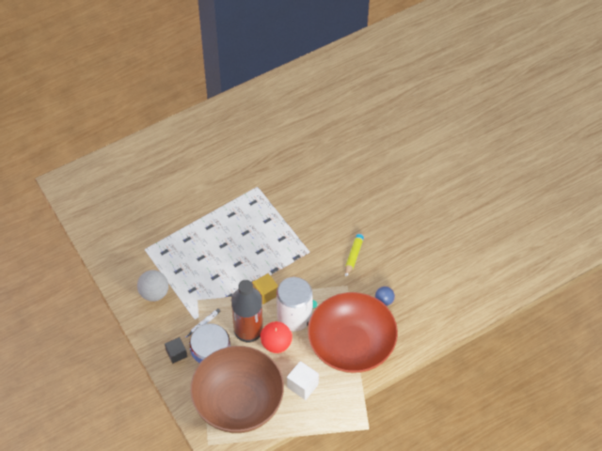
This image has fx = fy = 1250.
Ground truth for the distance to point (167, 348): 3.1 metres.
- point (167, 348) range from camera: 3.1 metres
